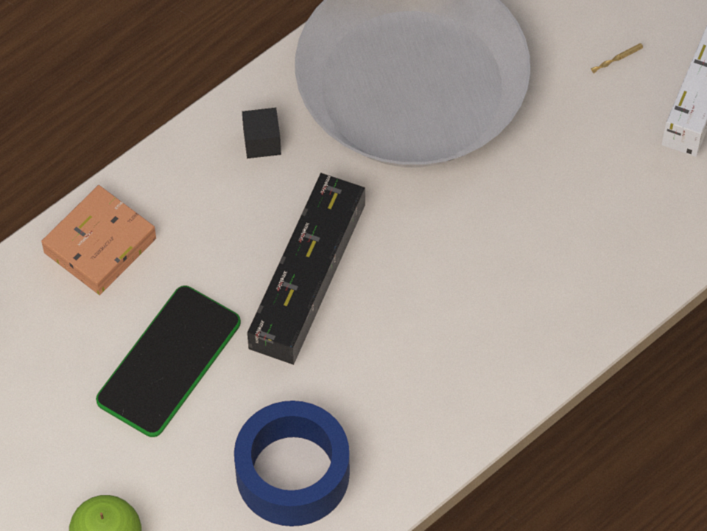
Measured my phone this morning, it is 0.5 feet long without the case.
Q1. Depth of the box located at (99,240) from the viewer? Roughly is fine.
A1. 8 feet

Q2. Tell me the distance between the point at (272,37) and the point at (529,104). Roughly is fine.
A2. 3 feet

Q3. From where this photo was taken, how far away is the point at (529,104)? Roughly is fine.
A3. 9 feet

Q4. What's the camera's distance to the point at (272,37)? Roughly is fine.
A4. 12 feet

